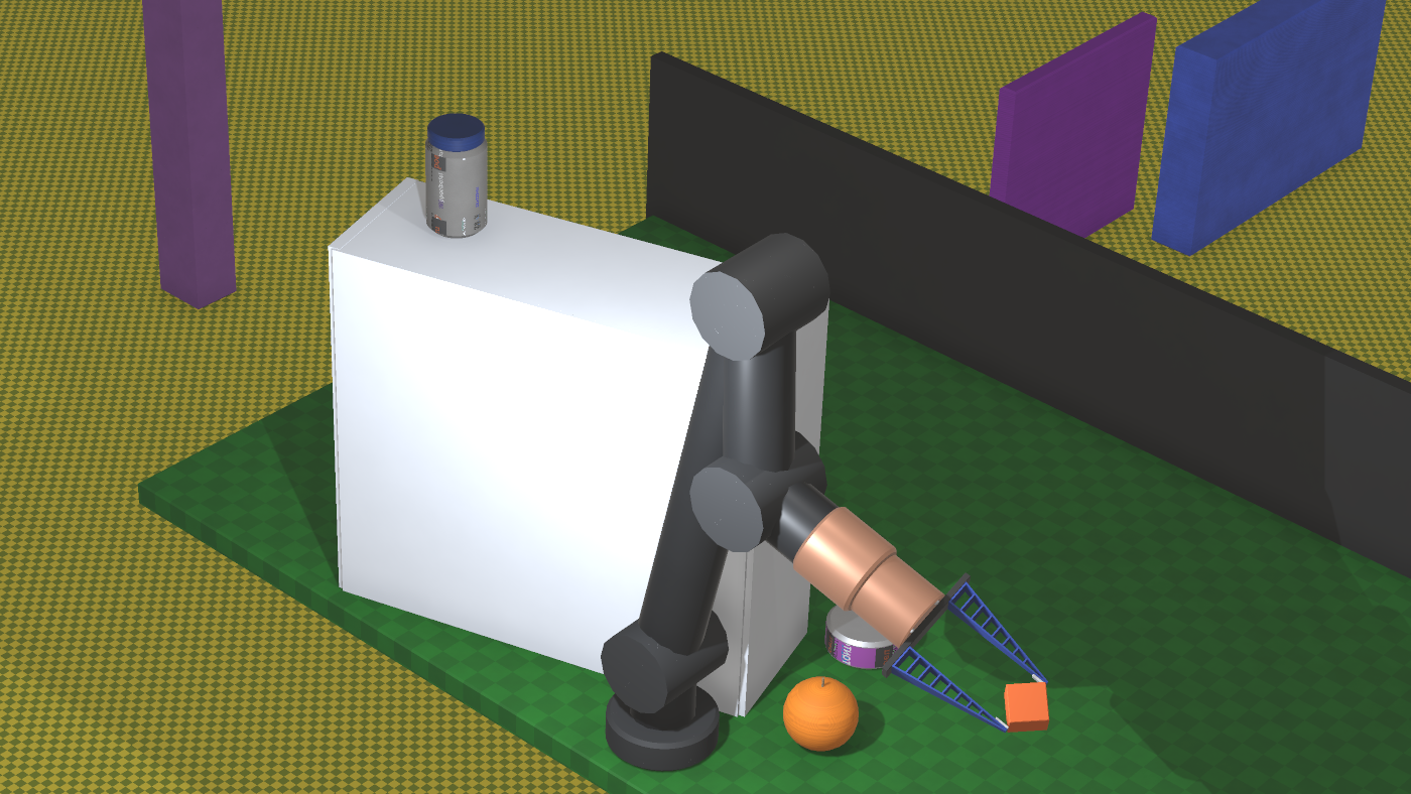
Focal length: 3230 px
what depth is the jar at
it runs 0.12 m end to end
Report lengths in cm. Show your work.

Actual size: about 12.0 cm (as stated)
Edge pixels: (456, 113), (456, 238)
Apparent size = 238 - 113 = 125 px
Distance = focal length * actual size / apparent size = 3230 * 12.0 / 125 = 310.1 cm
